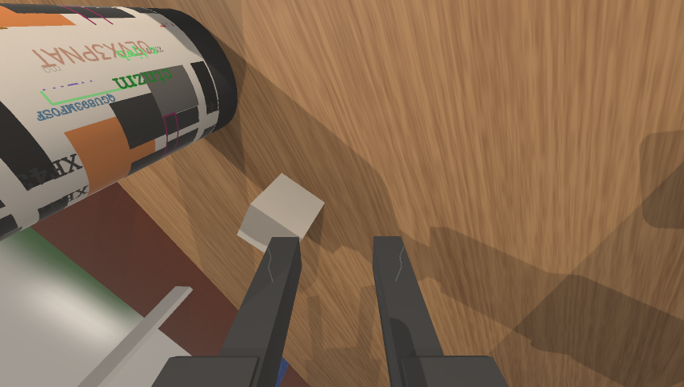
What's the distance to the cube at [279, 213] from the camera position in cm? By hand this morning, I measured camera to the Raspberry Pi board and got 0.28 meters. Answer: The depth is 13.6 cm.
